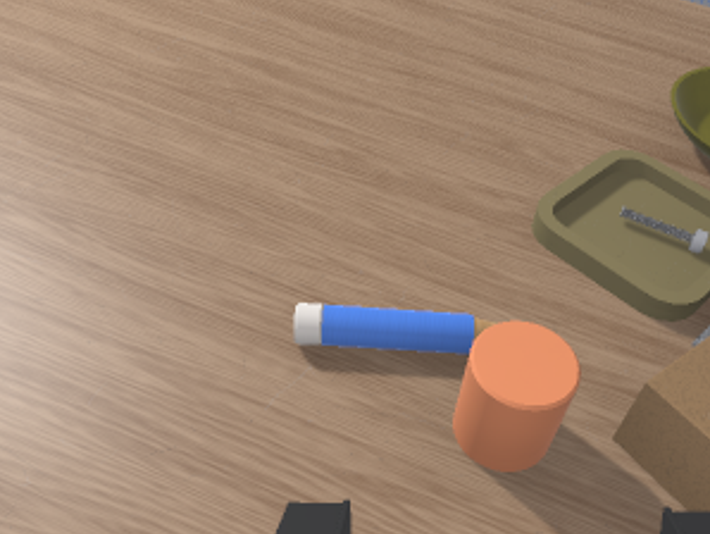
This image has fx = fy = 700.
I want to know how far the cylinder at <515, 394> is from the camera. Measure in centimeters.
22.6 cm
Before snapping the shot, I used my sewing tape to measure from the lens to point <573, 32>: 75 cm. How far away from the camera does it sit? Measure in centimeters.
75 cm
